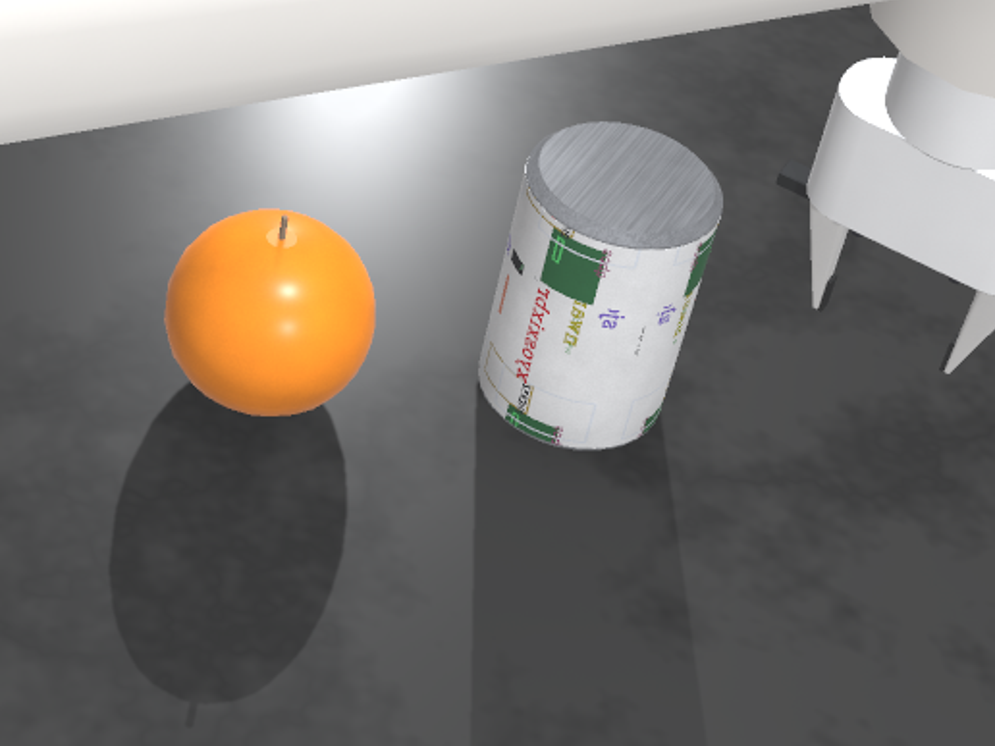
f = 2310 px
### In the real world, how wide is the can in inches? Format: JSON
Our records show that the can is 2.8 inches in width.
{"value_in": 2.8}

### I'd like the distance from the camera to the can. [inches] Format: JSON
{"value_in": 32.8}

